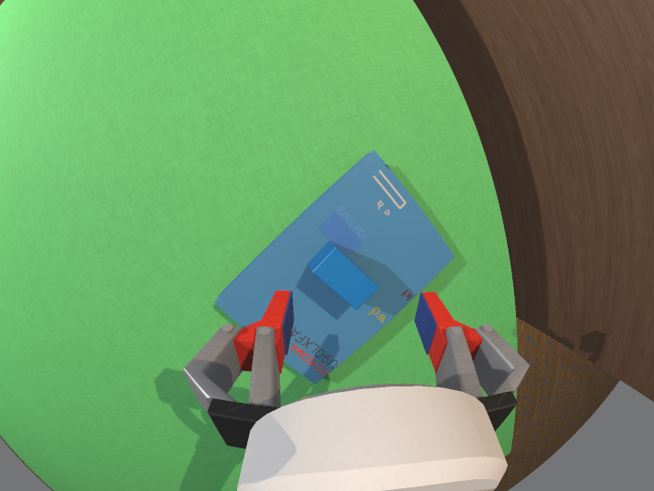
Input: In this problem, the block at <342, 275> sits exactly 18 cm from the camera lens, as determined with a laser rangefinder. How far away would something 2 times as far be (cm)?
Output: 36
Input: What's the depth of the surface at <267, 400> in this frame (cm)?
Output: 7
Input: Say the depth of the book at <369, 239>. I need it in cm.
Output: 21
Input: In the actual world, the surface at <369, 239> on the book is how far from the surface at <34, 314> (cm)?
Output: 38
